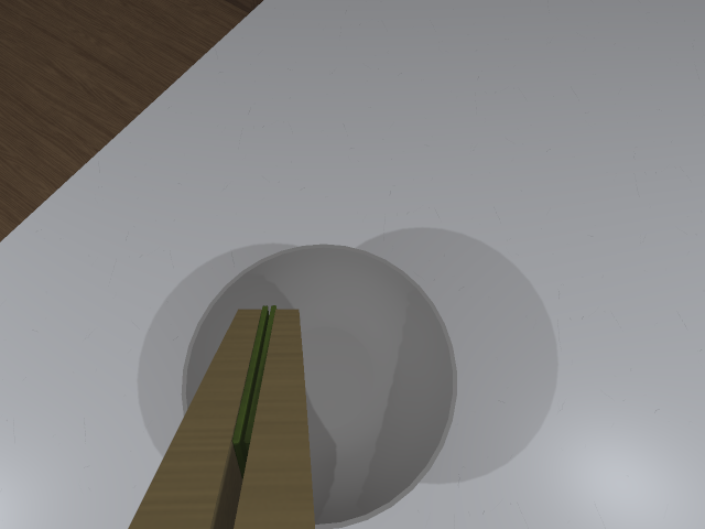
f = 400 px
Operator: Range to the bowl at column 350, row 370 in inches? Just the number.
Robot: 12.6
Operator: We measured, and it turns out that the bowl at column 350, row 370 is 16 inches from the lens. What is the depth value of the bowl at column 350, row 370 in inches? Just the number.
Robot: 16
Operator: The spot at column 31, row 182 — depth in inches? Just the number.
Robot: 67.4
